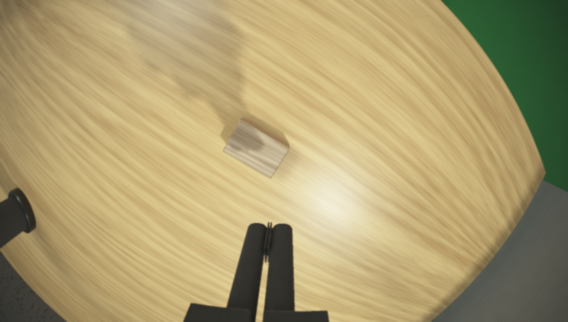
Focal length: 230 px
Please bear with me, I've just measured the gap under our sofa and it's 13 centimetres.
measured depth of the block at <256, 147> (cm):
19.6
